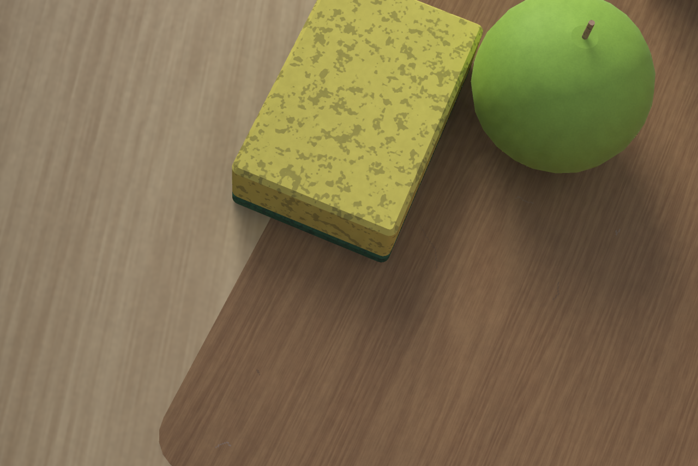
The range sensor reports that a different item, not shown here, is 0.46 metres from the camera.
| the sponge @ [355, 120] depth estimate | 0.485 metres |
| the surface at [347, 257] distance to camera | 0.493 metres |
